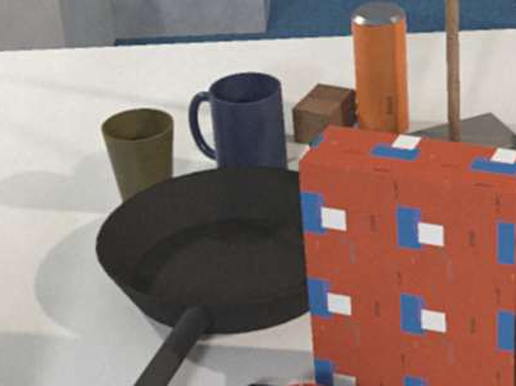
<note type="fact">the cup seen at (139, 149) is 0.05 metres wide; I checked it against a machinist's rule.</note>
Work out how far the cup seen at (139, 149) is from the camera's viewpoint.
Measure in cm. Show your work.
Physical span = 5.0 cm, as given
Edges: (109, 160), (173, 141)
Apparent span = √((173 - 109)² + (160 - 141)²) = 67 px
Focal length ≈ 1650 px
Distance from the camera = focal length × physical span / apparent span = 1650 × 5.0 / 67 = 123.1 cm
